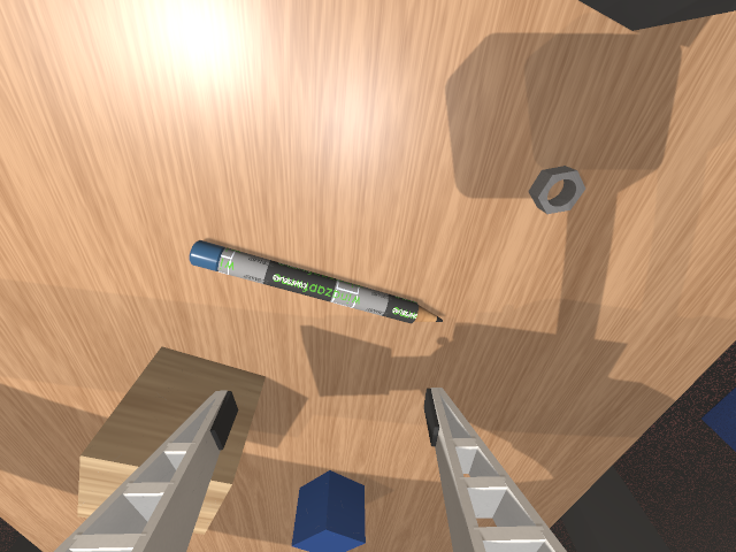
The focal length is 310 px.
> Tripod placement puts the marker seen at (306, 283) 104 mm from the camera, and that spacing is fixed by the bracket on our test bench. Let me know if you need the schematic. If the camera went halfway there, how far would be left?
52 mm
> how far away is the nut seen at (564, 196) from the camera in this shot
96 mm
